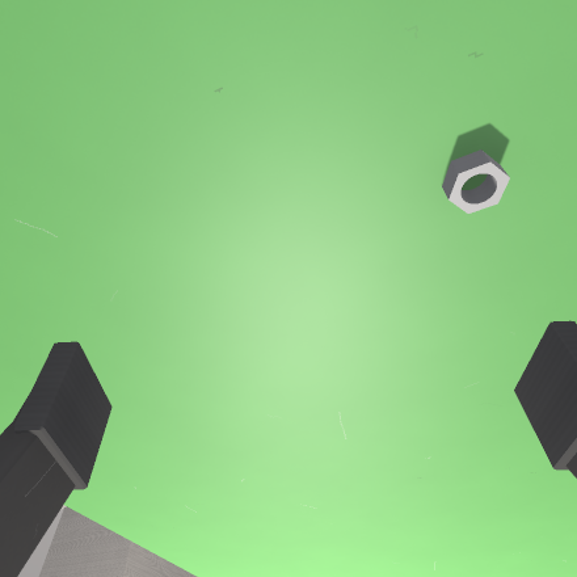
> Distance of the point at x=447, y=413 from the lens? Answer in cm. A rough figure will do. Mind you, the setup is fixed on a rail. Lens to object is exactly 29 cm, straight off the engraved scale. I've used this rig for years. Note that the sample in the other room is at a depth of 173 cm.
29 cm.
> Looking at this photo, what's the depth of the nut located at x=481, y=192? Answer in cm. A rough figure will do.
Around 17 cm.
